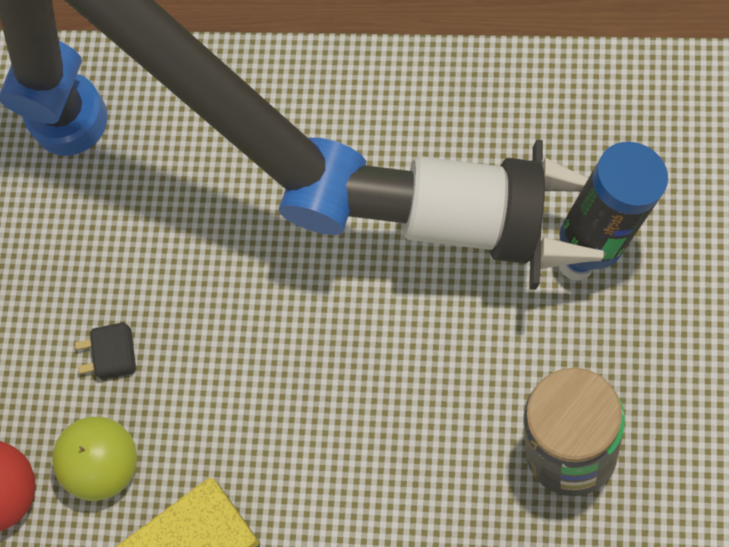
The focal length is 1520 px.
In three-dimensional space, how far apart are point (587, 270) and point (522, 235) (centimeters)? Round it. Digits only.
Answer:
12
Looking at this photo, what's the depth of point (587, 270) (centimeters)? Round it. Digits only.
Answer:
129
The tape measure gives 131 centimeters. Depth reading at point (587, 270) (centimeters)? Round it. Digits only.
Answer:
131
